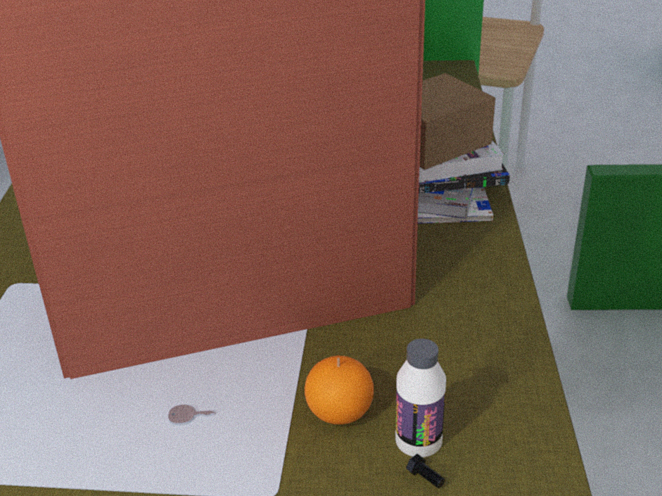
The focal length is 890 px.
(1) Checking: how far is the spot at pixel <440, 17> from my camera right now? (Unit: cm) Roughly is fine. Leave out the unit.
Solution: 170
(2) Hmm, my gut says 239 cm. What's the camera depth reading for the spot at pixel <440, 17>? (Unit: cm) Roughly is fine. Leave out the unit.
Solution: 170
